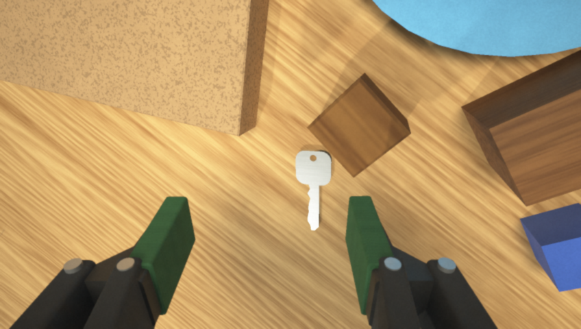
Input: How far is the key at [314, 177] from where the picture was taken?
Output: Its depth is about 0.187 m.
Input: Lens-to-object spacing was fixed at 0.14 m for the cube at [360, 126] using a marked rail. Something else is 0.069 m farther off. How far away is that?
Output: It works out to 0.209 m.
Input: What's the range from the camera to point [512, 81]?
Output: That's 0.146 m.
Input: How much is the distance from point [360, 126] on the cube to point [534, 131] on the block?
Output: 0.062 m
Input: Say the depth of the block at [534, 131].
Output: That's 0.109 m.
